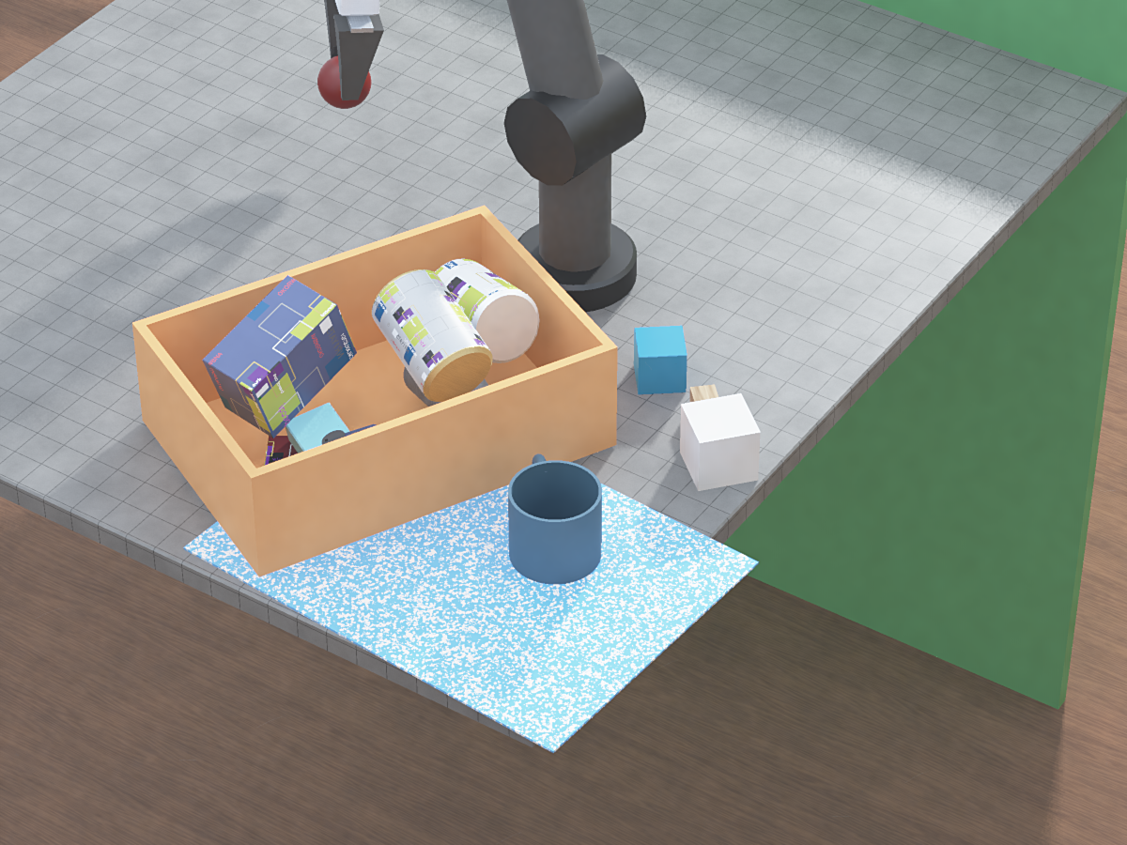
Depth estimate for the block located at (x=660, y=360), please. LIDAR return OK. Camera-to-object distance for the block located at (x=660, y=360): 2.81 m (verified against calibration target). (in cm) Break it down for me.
Depth: about 281.0 cm, as given
No estimate is needed, so the answer is 281.0 cm.
